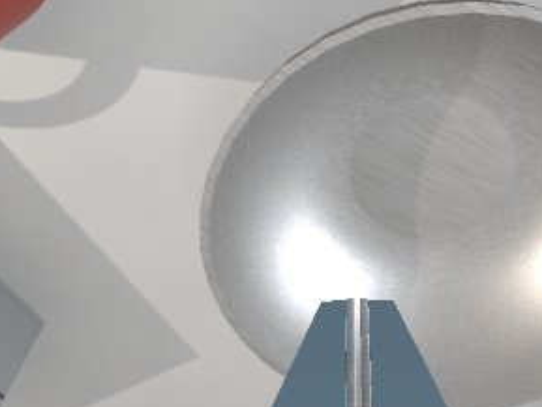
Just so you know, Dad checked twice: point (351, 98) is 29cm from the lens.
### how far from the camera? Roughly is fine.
29cm

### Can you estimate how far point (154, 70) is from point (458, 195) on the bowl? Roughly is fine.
~15cm

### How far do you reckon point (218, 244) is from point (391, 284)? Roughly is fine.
~10cm

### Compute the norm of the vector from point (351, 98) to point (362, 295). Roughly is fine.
~10cm

